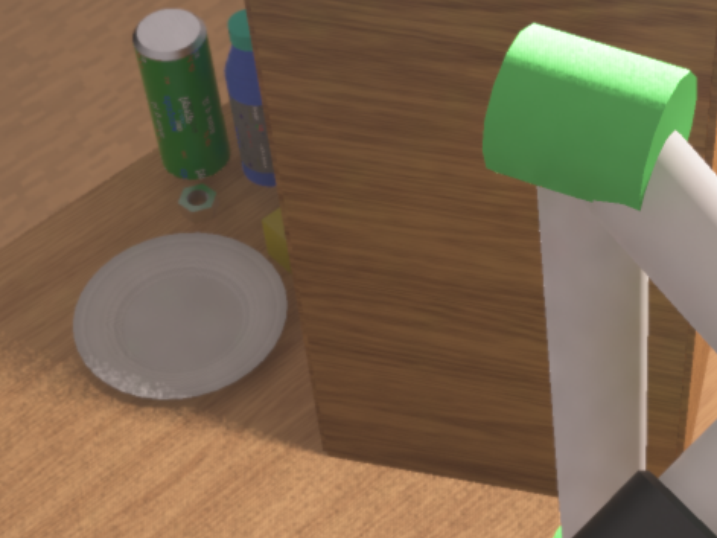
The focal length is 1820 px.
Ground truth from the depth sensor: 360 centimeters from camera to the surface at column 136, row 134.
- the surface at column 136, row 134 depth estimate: 360 centimeters
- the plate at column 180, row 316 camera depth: 172.5 centimeters
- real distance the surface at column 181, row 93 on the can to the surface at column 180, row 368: 26 centimeters
